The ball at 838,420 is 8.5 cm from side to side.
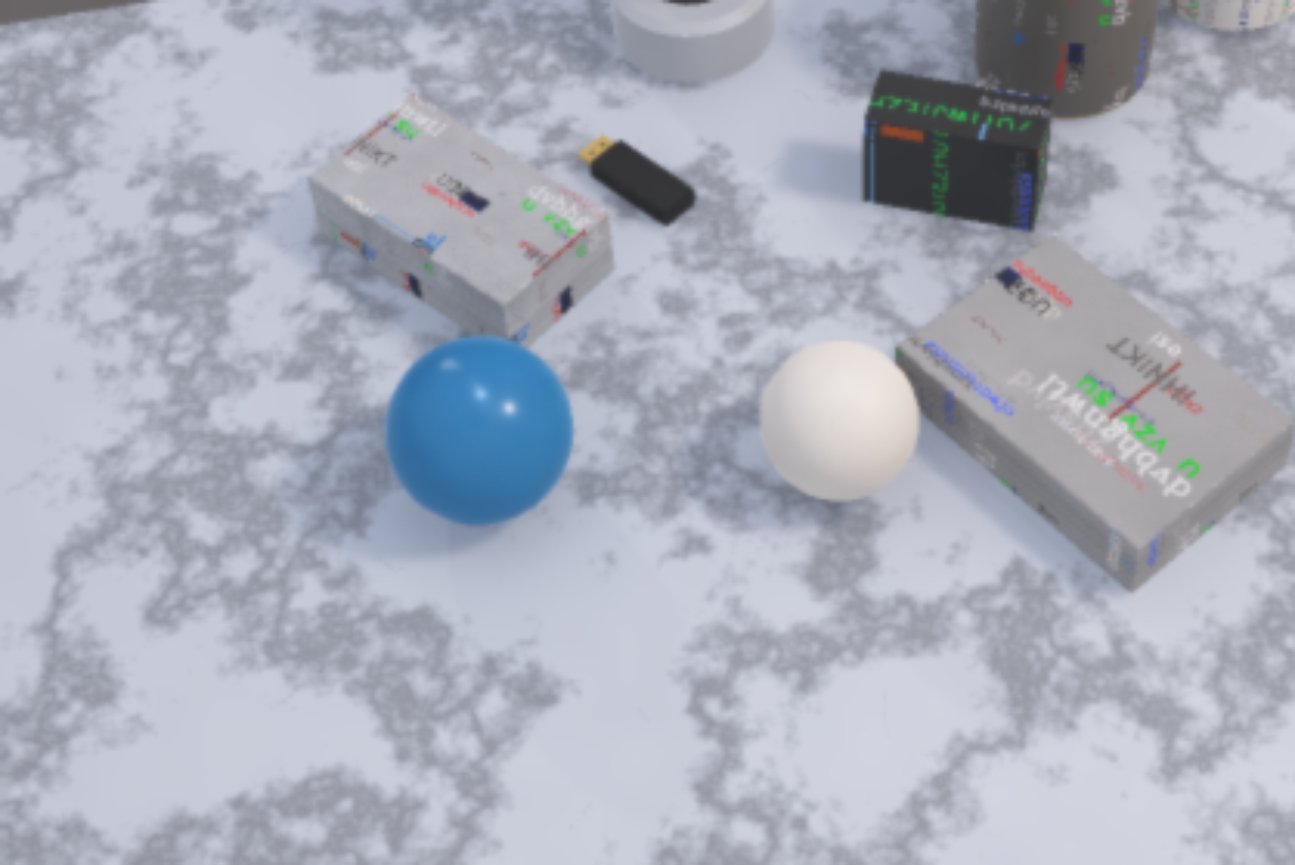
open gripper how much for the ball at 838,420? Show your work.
True size ≈ 8.5 cm (from the question)
There's nothing to calculate: the width is 8.5 cm.
